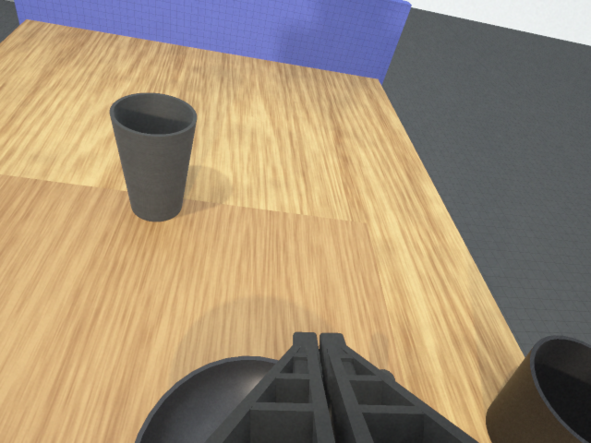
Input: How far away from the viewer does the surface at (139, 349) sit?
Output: 31.3cm
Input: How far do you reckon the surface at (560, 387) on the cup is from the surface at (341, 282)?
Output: 19.6cm
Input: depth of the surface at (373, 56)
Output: 76.6cm
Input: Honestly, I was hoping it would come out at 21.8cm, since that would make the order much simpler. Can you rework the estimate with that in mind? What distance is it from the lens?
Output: 76.6cm
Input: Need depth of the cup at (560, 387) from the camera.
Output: 32.4cm
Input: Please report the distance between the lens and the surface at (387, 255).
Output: 44.6cm
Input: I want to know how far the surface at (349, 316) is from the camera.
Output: 37.7cm
